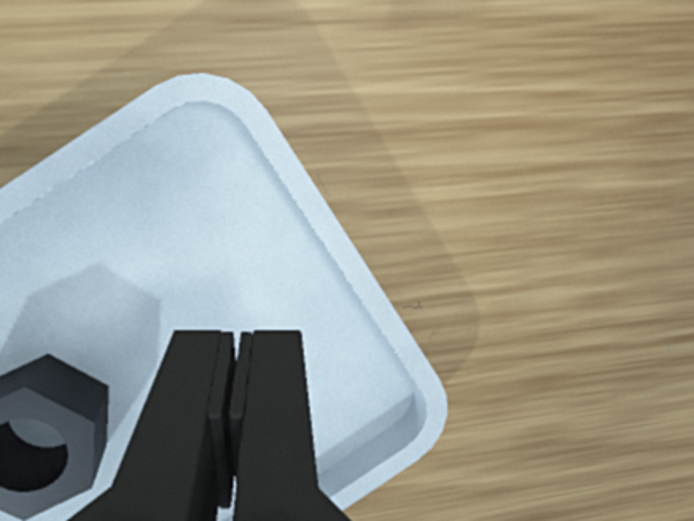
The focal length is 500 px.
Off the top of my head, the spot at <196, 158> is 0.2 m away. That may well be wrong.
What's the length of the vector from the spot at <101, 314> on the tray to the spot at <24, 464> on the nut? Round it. approximately 0.04 m
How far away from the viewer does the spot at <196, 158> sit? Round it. approximately 0.13 m
